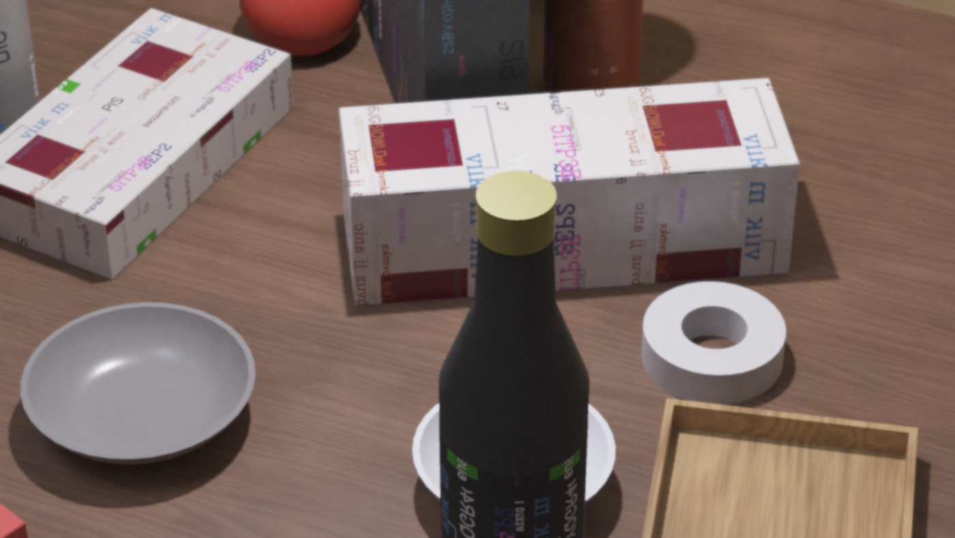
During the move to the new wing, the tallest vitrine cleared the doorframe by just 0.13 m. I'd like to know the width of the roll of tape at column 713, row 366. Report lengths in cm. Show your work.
Depth ≈ 119.7 cm
Opposite edges: (642, 335), (783, 350)
Apparent span = √((783 − 642)² + (350 − 335)²) = 142 px
Focal length ≈ 2520 px
Physical span = depth × apparent span / focal length = 119.7 × 142 / 2520 = 6.7 cm
